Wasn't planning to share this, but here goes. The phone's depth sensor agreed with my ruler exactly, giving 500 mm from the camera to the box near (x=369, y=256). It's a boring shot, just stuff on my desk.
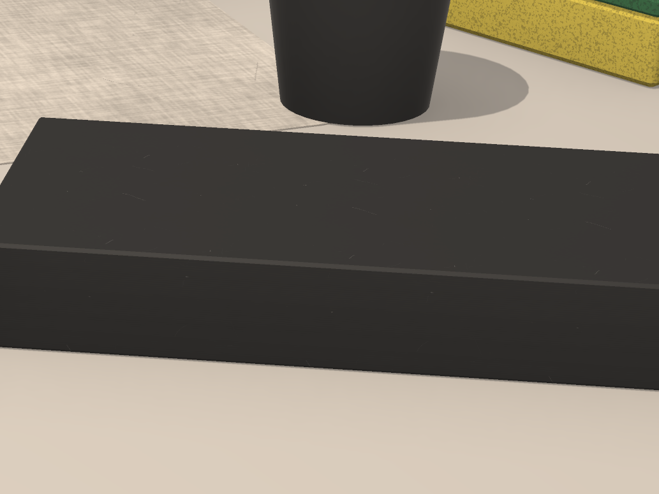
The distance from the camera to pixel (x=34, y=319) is 505 mm.
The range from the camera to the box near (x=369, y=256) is 500 mm.
